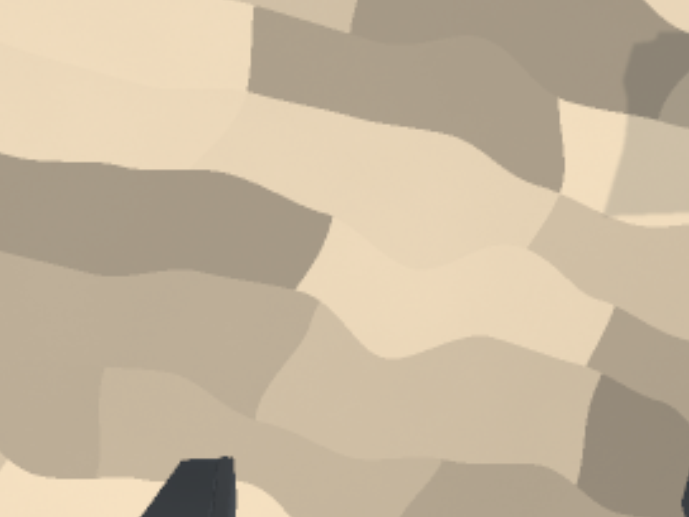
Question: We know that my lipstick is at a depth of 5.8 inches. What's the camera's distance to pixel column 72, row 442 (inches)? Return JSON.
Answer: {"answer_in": 8.2}

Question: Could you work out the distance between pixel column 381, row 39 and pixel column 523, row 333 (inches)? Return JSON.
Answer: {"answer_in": 2.3}

